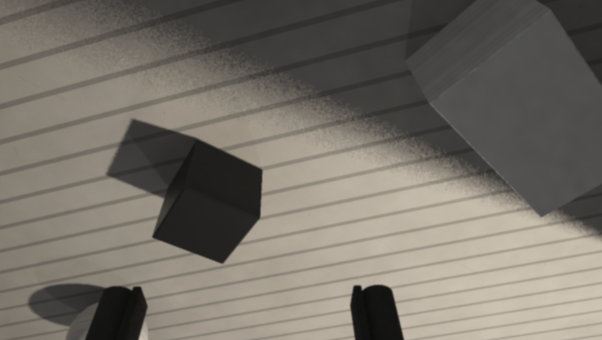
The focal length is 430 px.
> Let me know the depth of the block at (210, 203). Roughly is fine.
Approximately 25 centimeters.
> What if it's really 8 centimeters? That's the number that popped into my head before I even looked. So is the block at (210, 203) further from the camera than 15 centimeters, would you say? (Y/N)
Y
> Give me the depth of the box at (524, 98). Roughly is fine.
Estimated at 21 centimeters.
